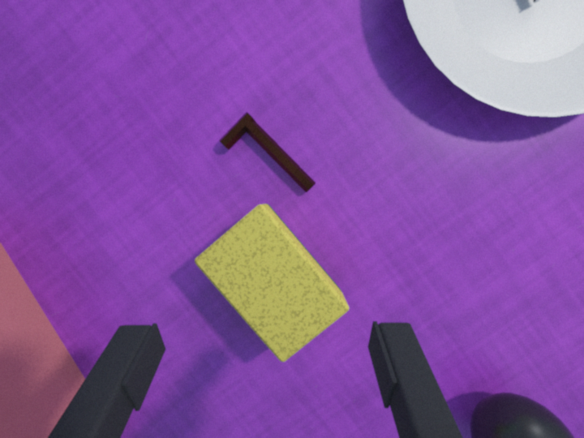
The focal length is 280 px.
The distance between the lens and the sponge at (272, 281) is 0.17 metres.
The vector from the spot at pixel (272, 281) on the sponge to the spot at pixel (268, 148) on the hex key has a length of 0.09 metres.
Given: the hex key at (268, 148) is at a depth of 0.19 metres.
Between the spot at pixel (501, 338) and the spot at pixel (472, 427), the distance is 0.06 metres.
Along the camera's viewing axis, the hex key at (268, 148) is 0.19 metres out.
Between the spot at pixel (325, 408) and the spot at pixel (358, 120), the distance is 0.21 metres.
